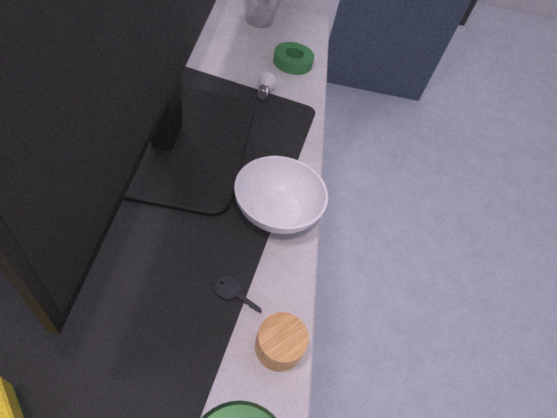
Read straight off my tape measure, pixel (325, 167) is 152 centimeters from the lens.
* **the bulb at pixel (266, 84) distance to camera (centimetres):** 62
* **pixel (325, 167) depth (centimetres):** 152
